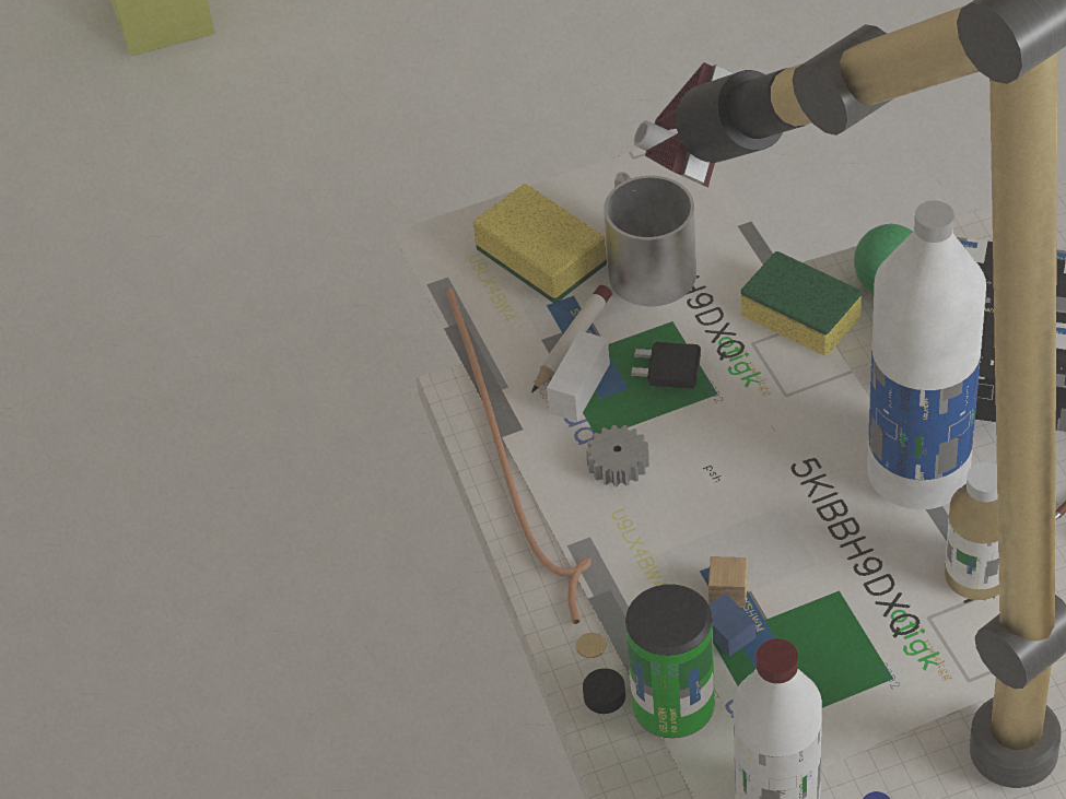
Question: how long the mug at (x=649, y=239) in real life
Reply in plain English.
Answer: The longest visible dimension of the mug at (x=649, y=239) is 0.12 m.

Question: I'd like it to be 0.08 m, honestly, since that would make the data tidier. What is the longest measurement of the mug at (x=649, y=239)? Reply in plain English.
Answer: The span of the mug at (x=649, y=239) along its longest direction is 0.12 m.

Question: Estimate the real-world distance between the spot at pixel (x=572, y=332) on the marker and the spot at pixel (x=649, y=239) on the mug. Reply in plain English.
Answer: The straight-line distance between the spot at pixel (x=572, y=332) on the marker and the spot at pixel (x=649, y=239) on the mug is 0.11 m.

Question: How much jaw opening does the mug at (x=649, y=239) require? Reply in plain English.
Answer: Edge to edge, the mug at (x=649, y=239) spans 0.08 m.

